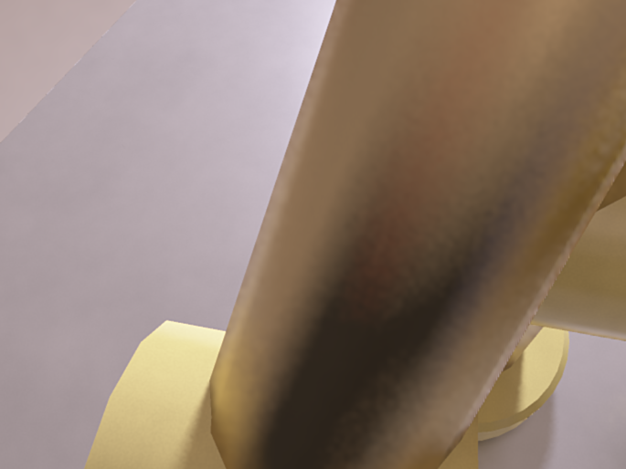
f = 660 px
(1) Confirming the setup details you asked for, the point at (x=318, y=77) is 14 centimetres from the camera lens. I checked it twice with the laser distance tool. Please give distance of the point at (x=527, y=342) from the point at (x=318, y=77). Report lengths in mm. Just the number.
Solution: 224
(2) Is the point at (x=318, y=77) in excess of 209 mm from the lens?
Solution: no
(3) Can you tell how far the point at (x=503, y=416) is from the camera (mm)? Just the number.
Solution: 353
